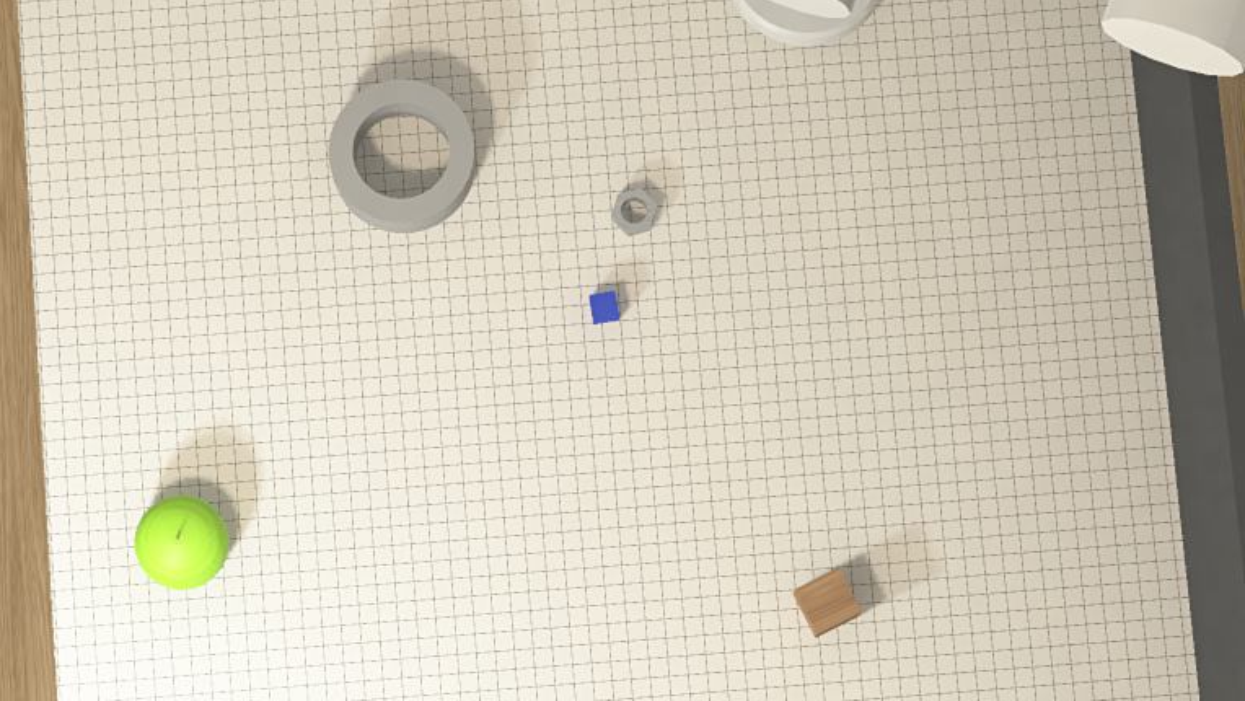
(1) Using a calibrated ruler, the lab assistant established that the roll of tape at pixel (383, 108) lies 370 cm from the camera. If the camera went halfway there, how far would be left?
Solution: 185 cm.
